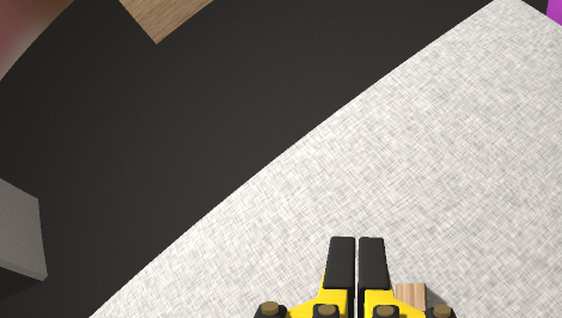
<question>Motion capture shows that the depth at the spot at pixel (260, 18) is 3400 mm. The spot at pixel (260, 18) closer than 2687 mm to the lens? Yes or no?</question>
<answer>No</answer>
